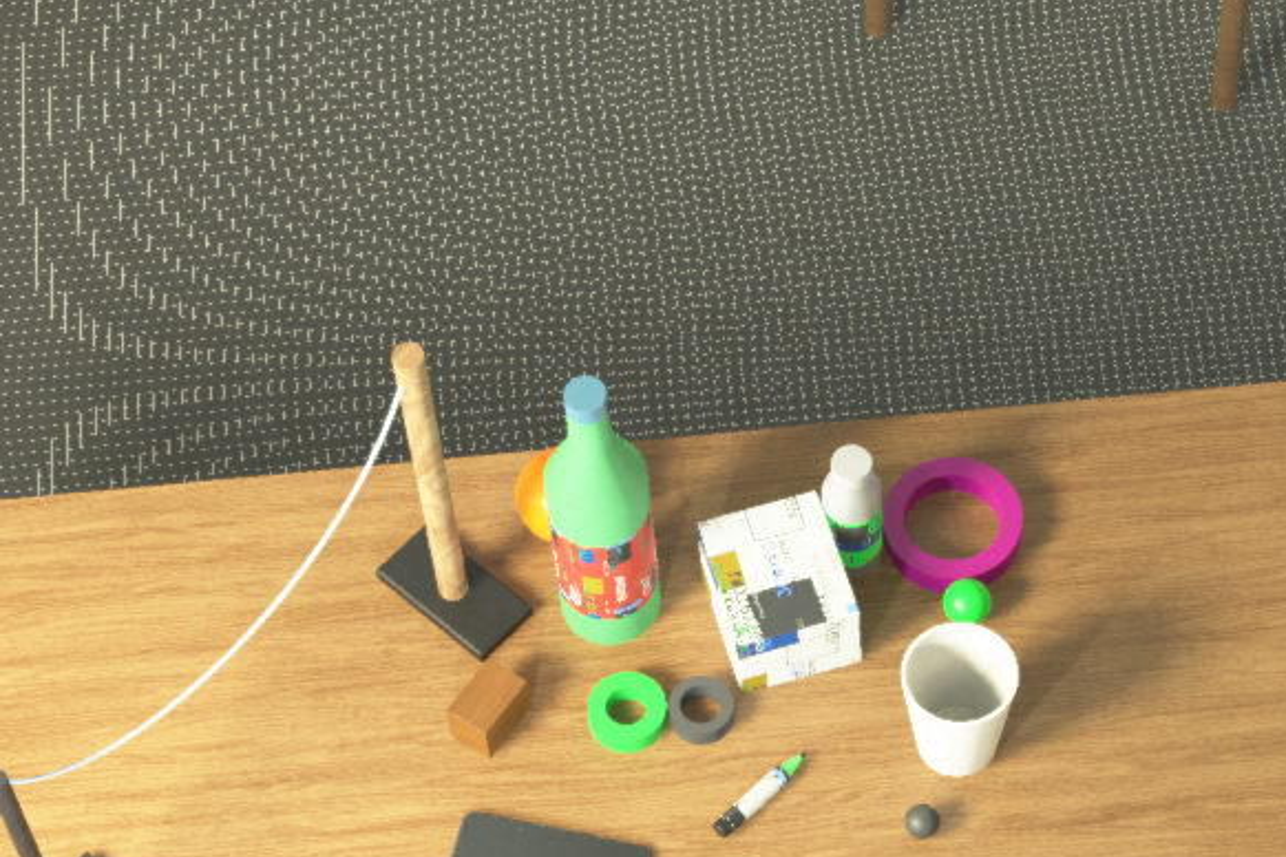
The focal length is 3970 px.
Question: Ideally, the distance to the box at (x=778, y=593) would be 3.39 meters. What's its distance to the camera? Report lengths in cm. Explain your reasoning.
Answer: Physical size ≈ 10.1 cm
Opposite edges: (715, 609), (844, 573)
Apparent size = √((844 - 715)² + (609 - 573)²) = 134 px
Distance from the camera = focal length × physical size / apparent size = 3970 × 10.1 / 134 = 299.2 cm
